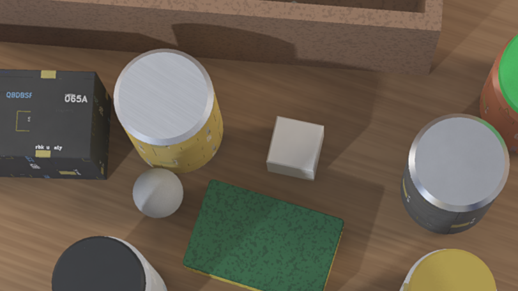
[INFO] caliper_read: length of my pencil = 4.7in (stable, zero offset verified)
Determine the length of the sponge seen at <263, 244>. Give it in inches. roughly 4.4in
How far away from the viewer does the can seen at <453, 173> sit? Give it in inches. roughly 39.1in
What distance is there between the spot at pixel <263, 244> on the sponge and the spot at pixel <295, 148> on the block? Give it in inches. roughly 3.1in
